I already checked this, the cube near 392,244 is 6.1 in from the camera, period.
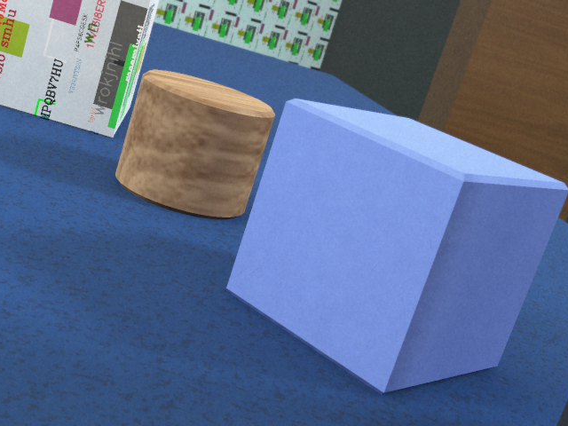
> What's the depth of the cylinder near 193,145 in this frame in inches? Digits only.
8.6
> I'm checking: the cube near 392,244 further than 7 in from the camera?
no
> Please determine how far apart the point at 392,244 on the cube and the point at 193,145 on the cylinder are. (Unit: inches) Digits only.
3.1
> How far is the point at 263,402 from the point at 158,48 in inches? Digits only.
16.3
